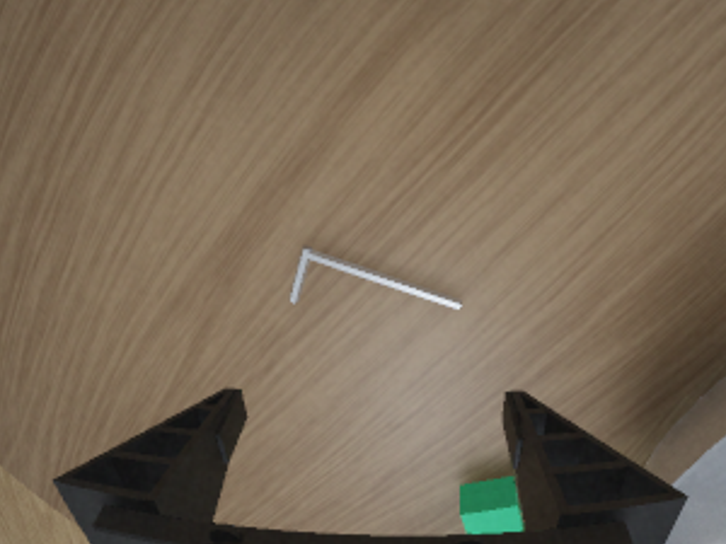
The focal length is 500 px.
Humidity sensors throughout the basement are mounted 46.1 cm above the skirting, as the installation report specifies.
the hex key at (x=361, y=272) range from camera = 16.6 cm
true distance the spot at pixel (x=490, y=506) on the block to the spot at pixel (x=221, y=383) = 12.5 cm
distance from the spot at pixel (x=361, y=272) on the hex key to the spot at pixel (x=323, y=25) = 8 cm
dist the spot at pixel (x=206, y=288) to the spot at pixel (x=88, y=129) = 7.6 cm
